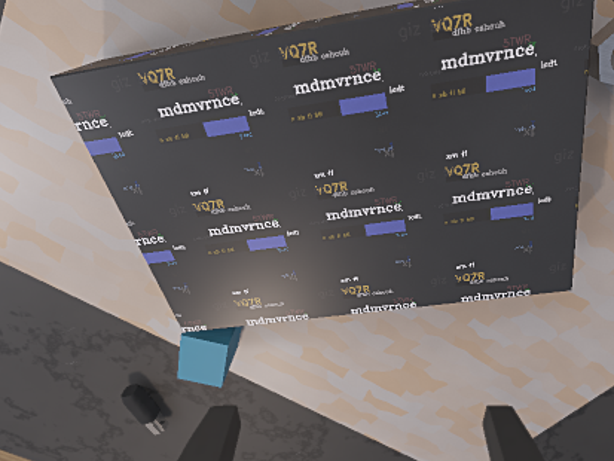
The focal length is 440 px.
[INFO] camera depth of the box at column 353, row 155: 18.9 centimeters
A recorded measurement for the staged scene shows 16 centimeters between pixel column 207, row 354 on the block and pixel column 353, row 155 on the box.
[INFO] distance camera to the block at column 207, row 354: 28.1 centimeters
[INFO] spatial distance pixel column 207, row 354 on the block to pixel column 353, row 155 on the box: 16 centimeters
